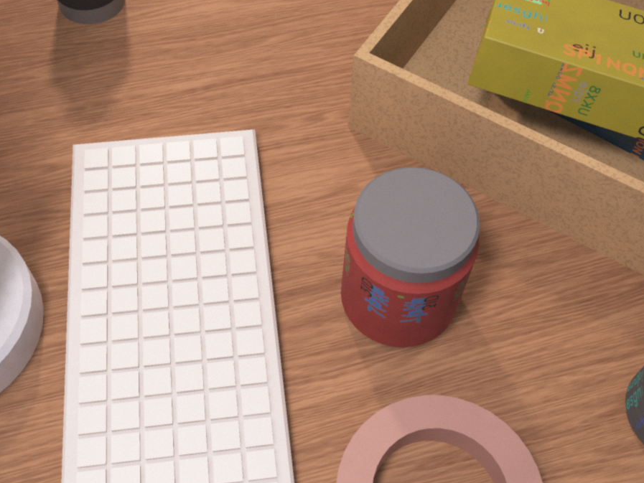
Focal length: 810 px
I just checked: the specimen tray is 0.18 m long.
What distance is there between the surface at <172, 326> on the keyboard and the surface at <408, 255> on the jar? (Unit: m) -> 0.162 m
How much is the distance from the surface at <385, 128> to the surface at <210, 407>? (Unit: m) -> 0.238 m
